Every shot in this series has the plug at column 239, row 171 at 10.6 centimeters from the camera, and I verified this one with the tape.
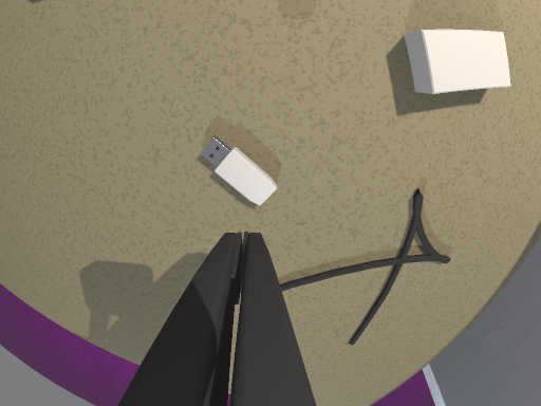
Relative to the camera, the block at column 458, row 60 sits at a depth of 7.3 centimeters.
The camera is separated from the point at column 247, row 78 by 9.5 centimeters.
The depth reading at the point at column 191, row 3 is 8.2 centimeters.
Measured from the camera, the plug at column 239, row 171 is 10.6 centimeters away.
